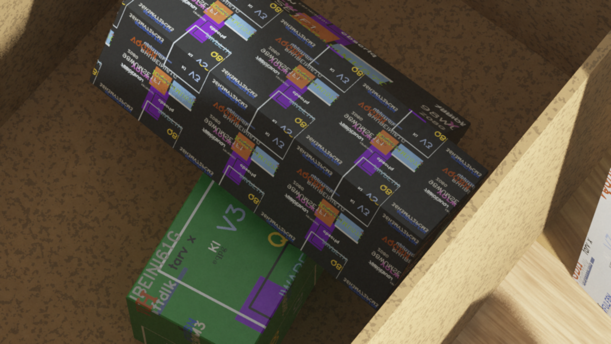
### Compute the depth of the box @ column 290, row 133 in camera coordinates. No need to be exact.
About 117 centimeters

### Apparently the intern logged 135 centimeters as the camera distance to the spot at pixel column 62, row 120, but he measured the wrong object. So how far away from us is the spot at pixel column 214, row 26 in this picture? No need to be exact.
About 120 centimeters

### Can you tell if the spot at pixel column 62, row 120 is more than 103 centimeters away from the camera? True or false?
True

